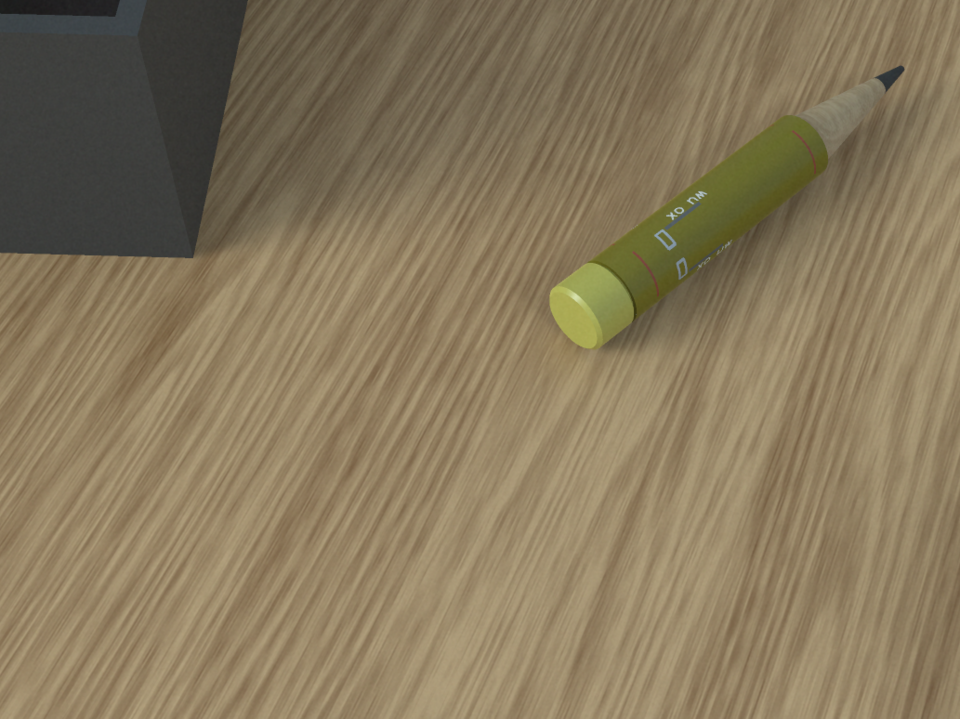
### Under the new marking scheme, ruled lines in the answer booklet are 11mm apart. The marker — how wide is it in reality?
18mm

